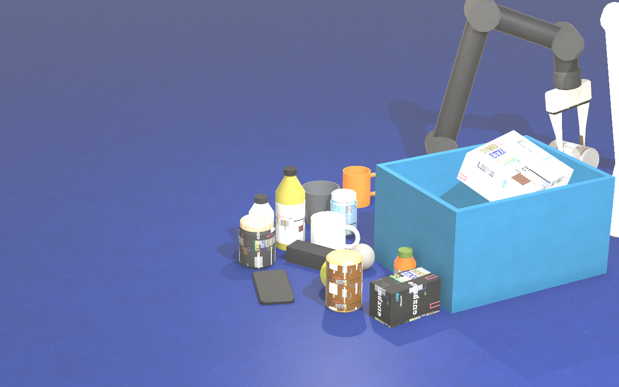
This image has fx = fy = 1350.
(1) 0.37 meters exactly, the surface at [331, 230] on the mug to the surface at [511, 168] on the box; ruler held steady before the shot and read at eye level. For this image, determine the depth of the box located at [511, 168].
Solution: 2.47 meters
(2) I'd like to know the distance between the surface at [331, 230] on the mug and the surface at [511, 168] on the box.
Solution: 0.37 meters
